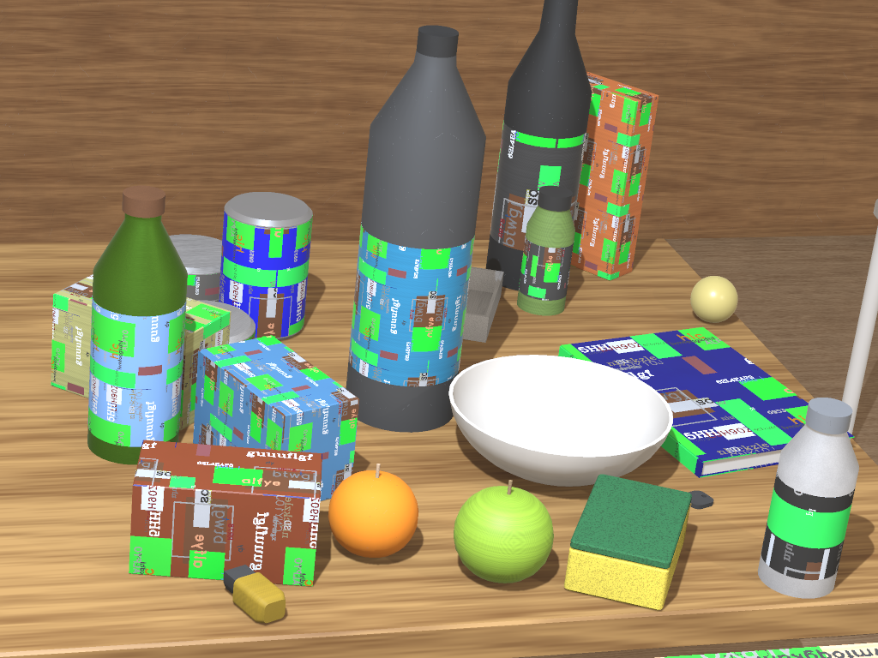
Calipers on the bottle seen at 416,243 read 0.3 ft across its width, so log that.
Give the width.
0.3 ft
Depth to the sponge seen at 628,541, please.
roughly 4.7 ft
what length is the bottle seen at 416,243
roughly 1.1 ft
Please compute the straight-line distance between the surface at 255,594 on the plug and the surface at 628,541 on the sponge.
roughly 0.9 ft
